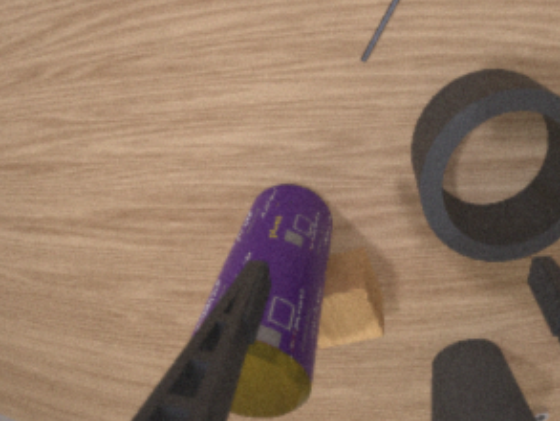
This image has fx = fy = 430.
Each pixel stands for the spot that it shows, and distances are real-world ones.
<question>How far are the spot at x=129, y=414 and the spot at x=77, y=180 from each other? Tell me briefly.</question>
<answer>~309 millimeters</answer>
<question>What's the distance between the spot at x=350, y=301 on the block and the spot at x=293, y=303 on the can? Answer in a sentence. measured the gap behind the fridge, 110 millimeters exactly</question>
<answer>I get 81 millimeters.</answer>
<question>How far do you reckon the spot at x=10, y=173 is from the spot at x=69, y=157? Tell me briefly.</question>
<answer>About 76 millimeters.</answer>
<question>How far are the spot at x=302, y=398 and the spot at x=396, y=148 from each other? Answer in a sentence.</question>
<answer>My estimate is 149 millimeters.</answer>
